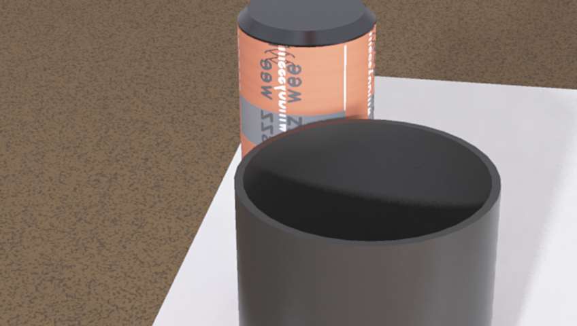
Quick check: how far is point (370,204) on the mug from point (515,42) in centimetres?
113.9
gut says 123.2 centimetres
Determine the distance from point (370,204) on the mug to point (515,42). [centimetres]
113.9
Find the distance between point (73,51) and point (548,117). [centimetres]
96.1
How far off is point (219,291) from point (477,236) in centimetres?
17.9
